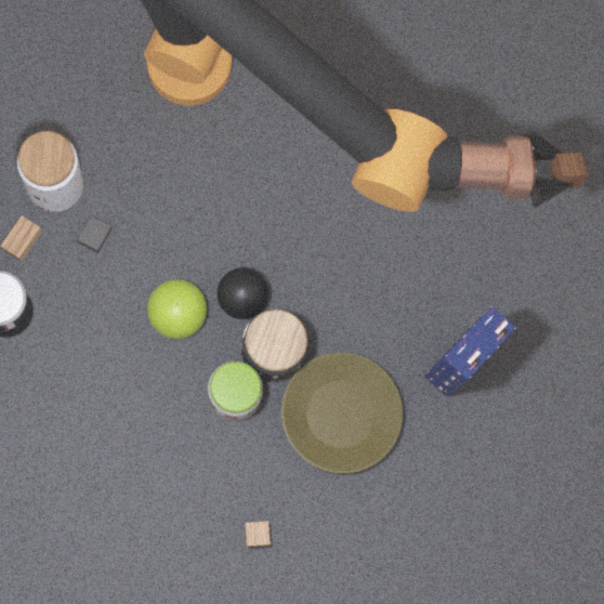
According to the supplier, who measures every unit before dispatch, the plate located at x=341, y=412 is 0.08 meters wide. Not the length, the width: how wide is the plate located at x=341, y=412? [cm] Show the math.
Actual size ≈ 8.0 cm, as given
No estimate is needed, so the answer is 8.0 cm.
